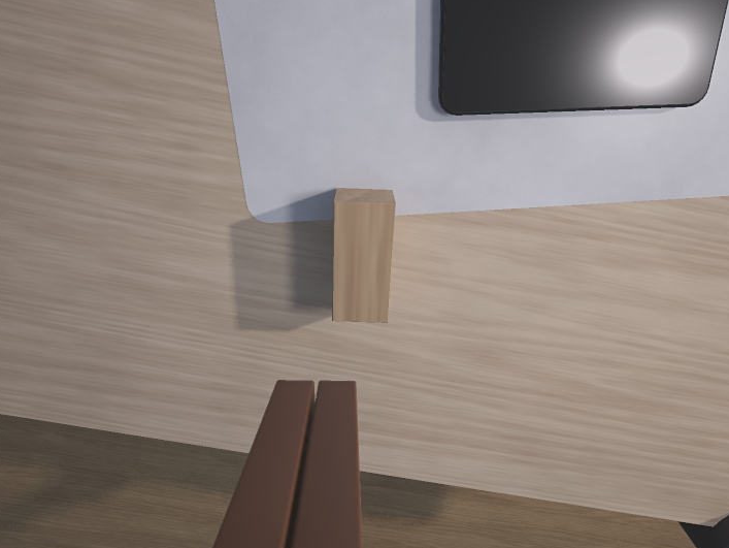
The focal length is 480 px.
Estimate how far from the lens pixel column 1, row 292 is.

0.329 meters.

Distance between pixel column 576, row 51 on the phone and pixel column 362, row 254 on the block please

0.164 meters.

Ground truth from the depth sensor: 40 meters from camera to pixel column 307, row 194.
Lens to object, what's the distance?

About 0.303 meters, going by the photo. Is 40 meters a typo?

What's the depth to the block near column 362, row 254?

0.28 meters.

